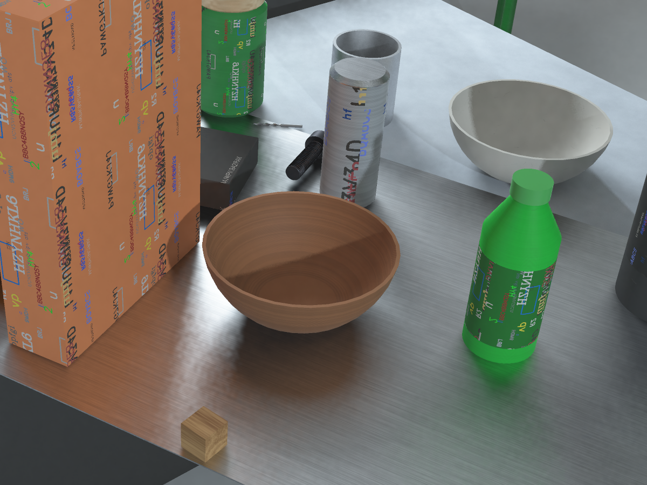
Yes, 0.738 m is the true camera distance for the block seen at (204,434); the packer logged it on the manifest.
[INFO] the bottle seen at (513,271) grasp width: 0.058 m
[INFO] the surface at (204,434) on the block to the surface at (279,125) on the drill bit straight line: 0.462 m
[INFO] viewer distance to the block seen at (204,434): 0.738 m
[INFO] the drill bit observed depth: 1.126 m
